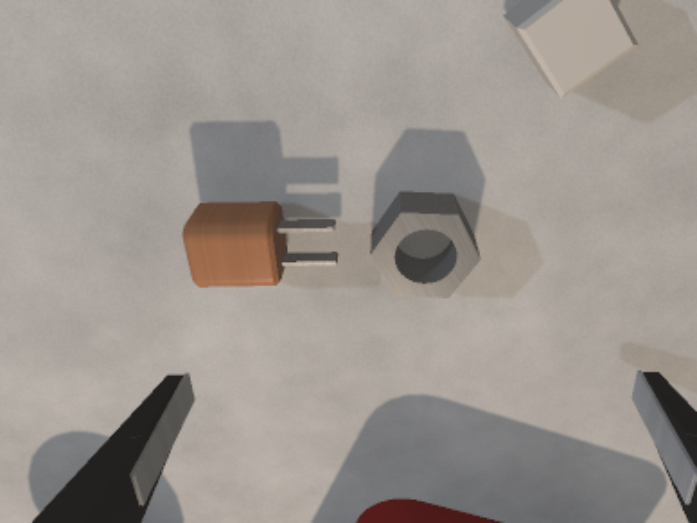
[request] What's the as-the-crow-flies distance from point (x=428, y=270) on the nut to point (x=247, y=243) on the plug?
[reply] Around 6.3 cm
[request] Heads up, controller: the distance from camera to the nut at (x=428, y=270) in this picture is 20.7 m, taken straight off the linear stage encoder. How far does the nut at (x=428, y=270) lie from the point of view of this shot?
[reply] 20.7 m can't be right. It looks like about 20.7 cm.
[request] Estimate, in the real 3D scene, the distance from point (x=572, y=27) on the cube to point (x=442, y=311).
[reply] Around 11.3 cm
